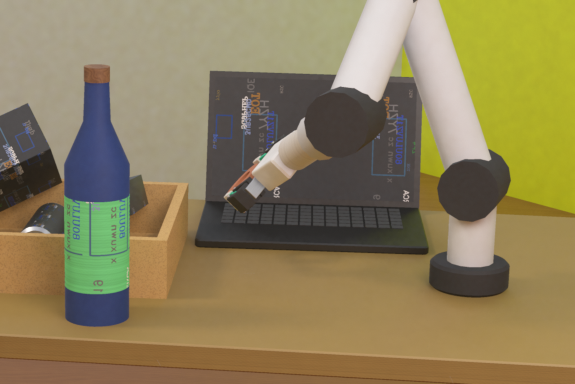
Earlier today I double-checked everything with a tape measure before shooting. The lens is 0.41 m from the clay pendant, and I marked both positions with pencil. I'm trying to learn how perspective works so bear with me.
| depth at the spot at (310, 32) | 5.52 m |
